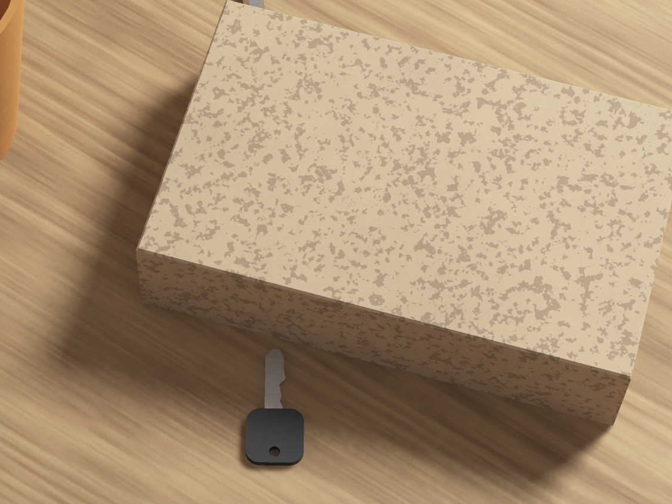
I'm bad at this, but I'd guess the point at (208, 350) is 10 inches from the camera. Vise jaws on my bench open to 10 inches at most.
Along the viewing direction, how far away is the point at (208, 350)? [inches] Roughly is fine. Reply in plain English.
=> Measured from the camera, the point at (208, 350) is 31 inches away.
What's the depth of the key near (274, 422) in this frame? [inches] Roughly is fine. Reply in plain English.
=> The depth at the key near (274, 422) is 30 inches.
